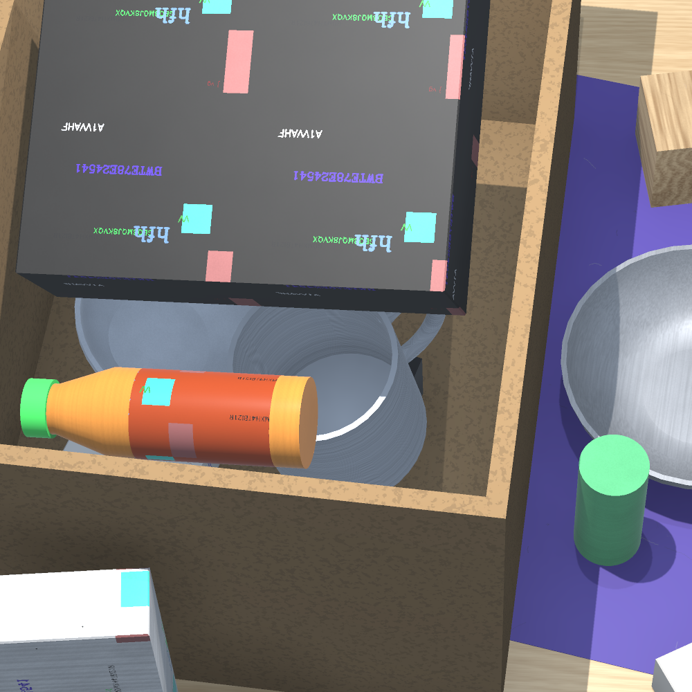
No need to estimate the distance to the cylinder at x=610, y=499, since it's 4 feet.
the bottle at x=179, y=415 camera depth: 4 feet
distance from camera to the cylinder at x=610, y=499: 4 feet
